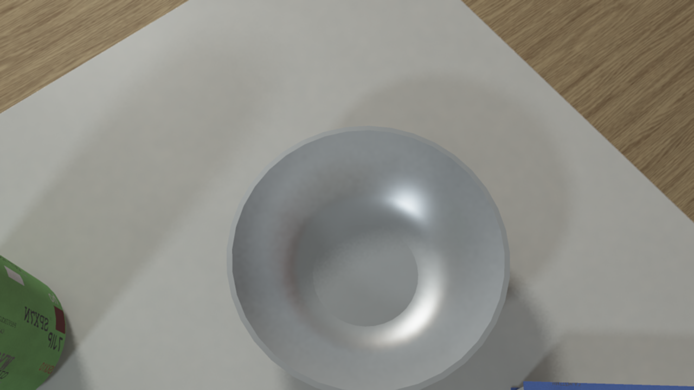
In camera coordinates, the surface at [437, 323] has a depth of 39.4 centimetres.
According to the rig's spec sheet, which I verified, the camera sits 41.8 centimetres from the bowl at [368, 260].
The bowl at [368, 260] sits 41.8 centimetres from the camera.
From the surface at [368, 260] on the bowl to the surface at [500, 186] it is 10.1 centimetres.
